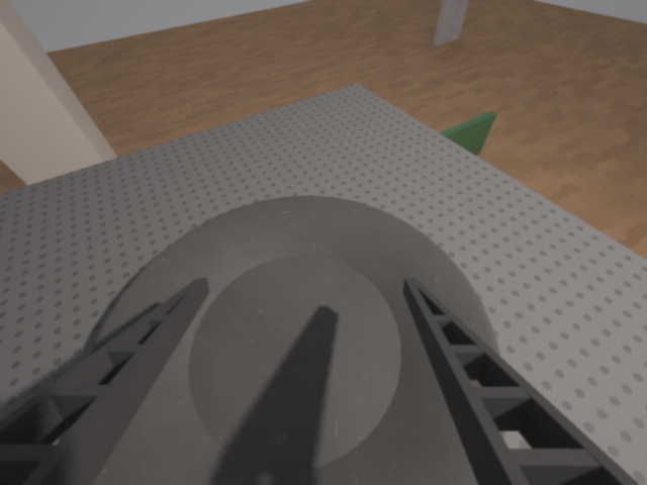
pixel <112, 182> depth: 25.3 cm
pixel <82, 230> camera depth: 21.7 cm
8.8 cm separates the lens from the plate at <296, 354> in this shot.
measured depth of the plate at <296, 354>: 8.8 cm
